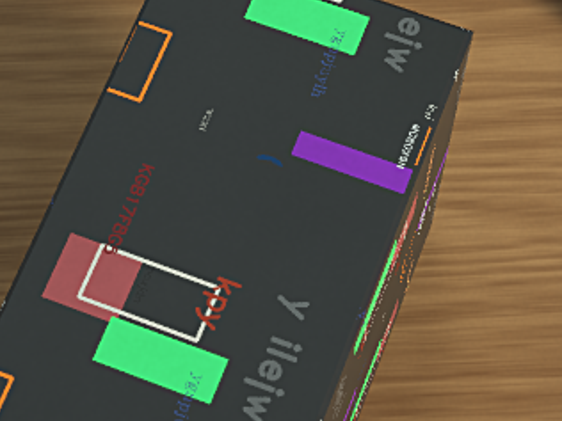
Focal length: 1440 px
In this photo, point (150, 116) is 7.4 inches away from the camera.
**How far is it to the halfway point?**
3.7 inches

